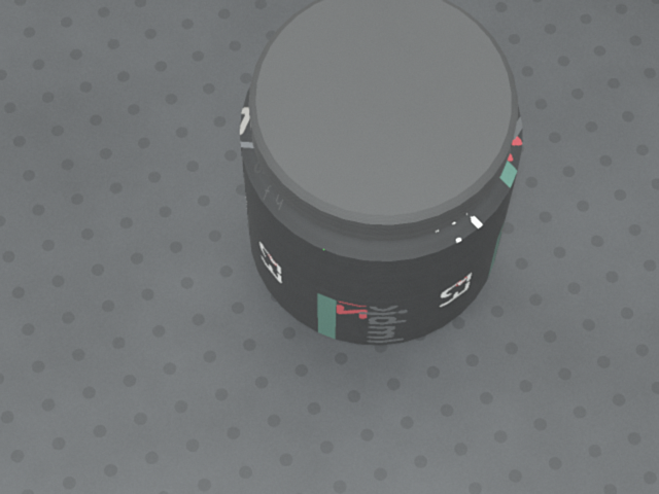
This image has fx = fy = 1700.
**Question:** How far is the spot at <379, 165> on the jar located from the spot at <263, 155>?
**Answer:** Just about 32 mm.

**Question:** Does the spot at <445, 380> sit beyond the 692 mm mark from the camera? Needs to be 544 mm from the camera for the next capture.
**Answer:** Nope

